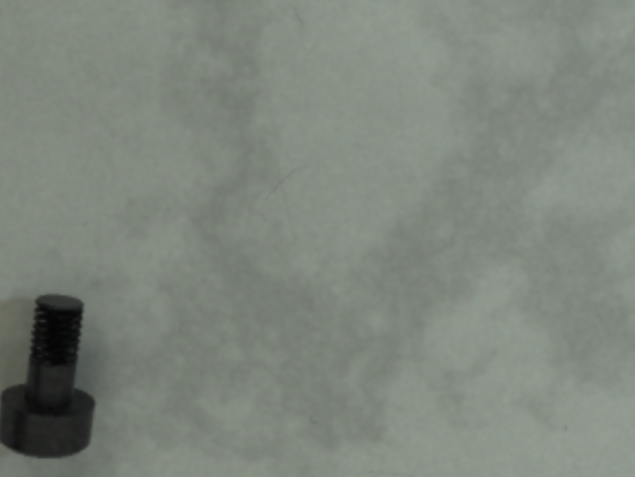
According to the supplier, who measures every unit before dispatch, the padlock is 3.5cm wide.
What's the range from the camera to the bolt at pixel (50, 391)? 23.5cm.
